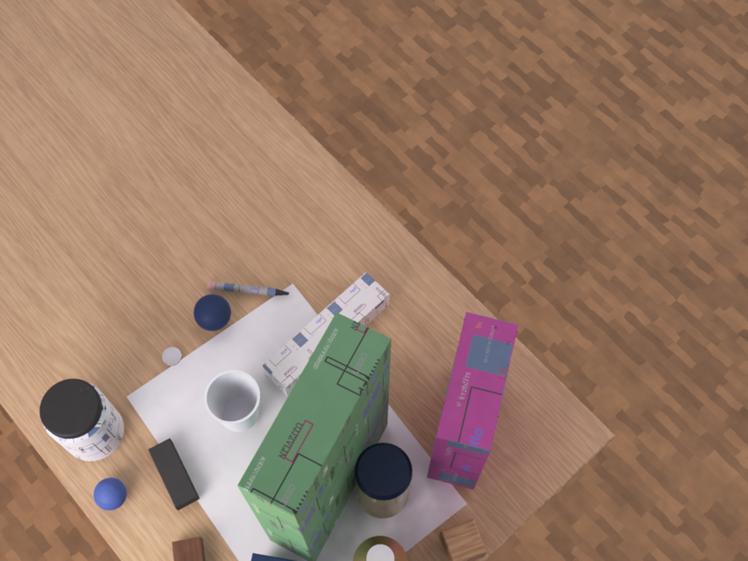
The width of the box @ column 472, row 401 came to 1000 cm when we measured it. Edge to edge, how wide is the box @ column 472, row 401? 1000 cm can't be right. It looks like about 6 cm.
